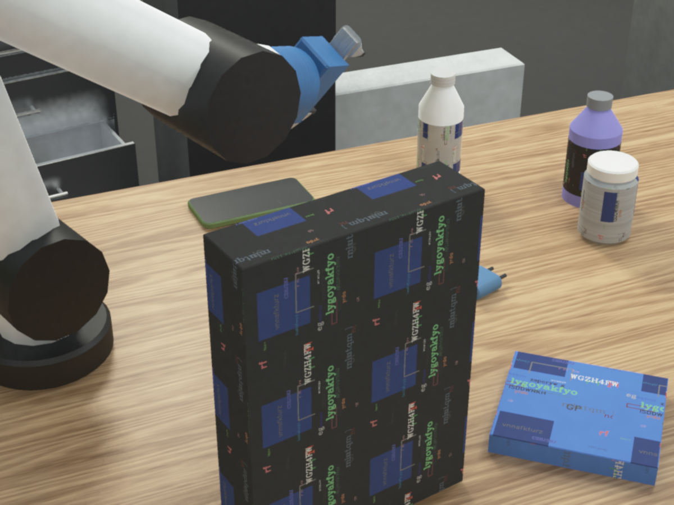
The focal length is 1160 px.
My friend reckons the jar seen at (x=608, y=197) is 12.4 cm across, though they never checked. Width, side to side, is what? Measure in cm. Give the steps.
Depth ≈ 132.5 cm
Endpoints: (581, 193), (635, 201)
Size in the image = √((635 − 581)² + (201 − 193)²) = 55 px
Physical size = depth × size in the image ÷ focal length = 132.5 × 55 ÷ 1160 = 6.3 cm
